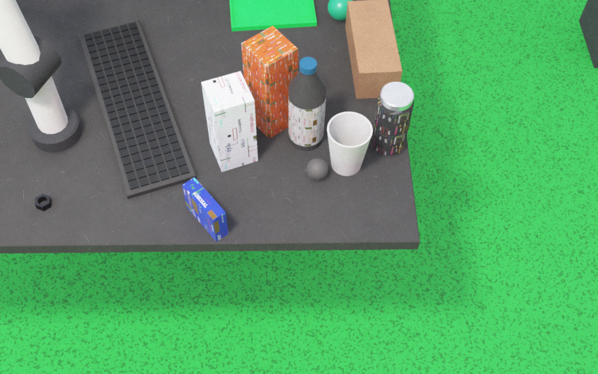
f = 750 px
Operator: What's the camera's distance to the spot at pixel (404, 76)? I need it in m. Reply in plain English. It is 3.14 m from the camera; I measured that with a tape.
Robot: The depth is 3.14 m.
